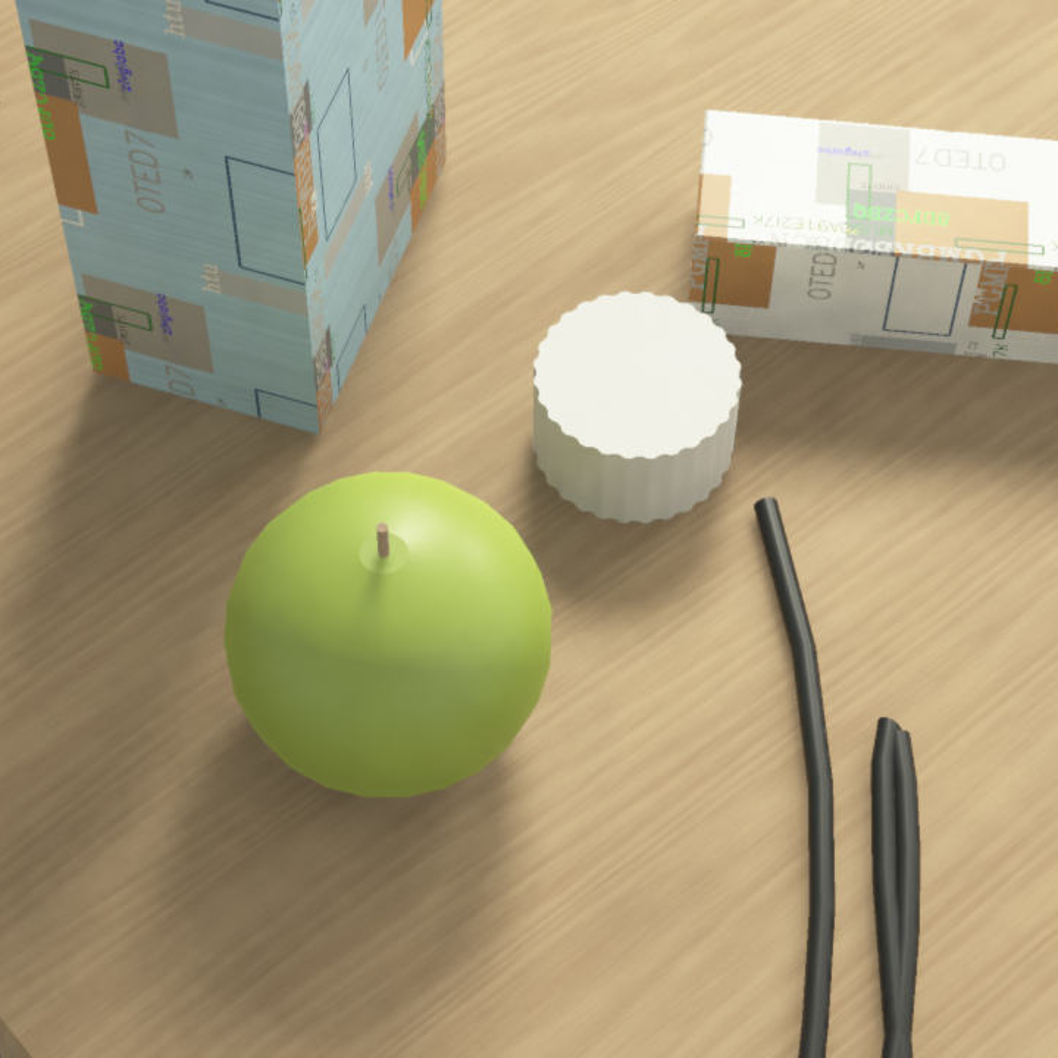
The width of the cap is 5 cm.
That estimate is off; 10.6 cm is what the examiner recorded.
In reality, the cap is 10.6 cm wide.
